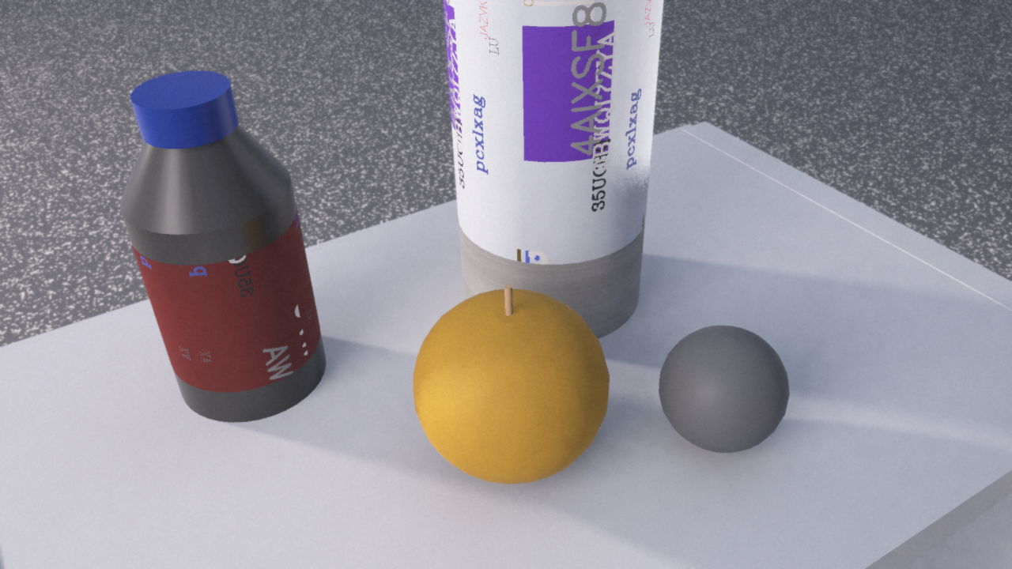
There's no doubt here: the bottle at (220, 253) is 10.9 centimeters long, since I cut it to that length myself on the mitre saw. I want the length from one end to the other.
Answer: 10.9 centimeters.
